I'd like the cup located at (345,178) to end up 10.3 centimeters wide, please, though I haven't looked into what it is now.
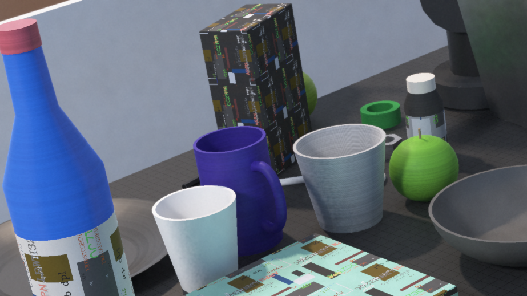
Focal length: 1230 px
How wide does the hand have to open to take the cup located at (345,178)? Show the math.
Distance from the camera ≈ 117.1 cm
Endpoints: (303, 178), (383, 178)
Size in pixels = 383 - 303 = 80 px
Physical size = distance from the camera · size in pixels / focal length = 117.1 · 80 / 1230 = 7.6 cm
